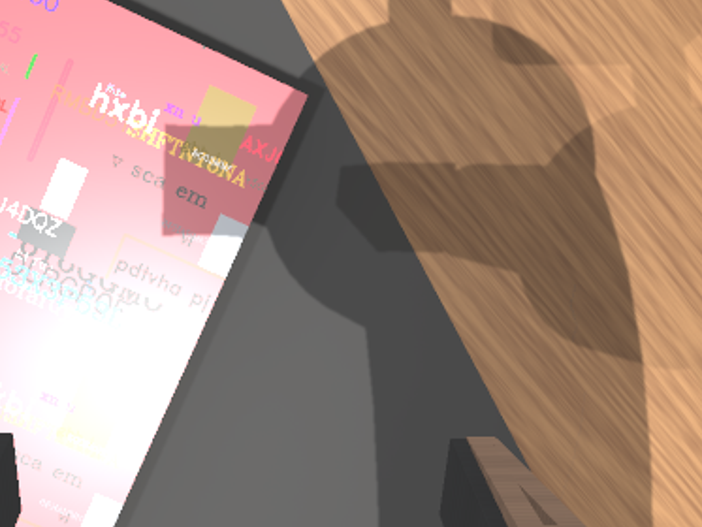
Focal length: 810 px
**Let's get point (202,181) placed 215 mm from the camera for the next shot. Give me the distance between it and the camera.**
256 mm

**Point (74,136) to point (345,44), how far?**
97 mm

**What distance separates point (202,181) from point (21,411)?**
96 mm

